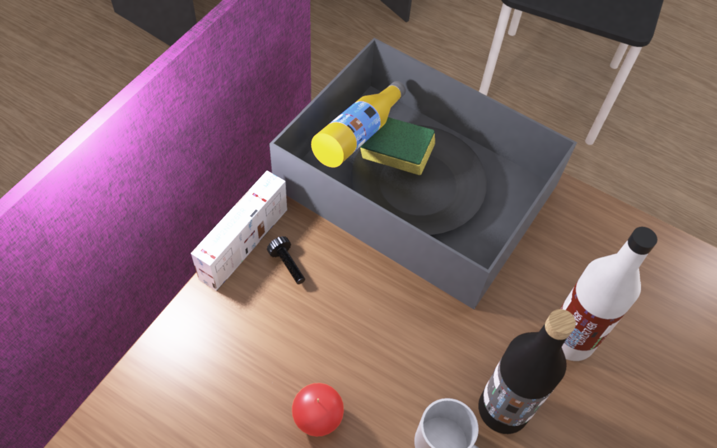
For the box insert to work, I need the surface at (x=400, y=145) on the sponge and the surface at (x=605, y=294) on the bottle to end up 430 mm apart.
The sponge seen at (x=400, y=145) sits 1232 mm from the camera.
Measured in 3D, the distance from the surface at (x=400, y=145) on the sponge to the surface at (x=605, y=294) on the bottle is 439 mm.
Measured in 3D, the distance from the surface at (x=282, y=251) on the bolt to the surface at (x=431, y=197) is 279 mm.
